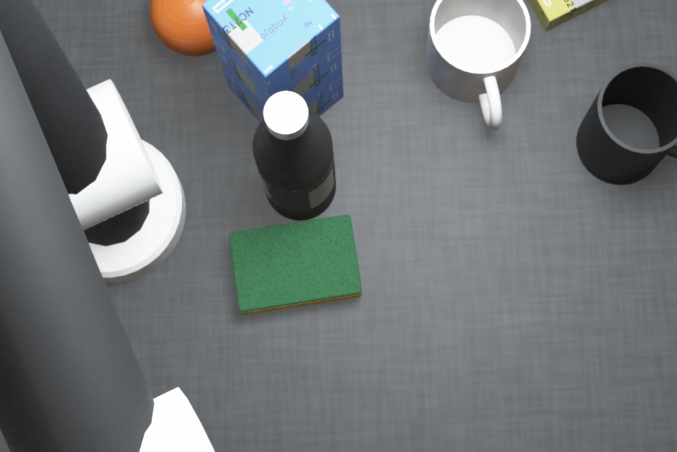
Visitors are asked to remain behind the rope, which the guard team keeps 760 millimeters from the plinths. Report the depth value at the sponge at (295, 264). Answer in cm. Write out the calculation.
Physical size ~ 10.0 cm
Edge pixels: (234, 274), (356, 255)
Size in the image = sqrt((356 - 234)**2 + (274 - 255)**2) = 123 px
Focal length ~ 1390 px
Distance from the camera = focal length * physical size / size in the image = 1390 * 10.0 / 123 = 113.0 cm
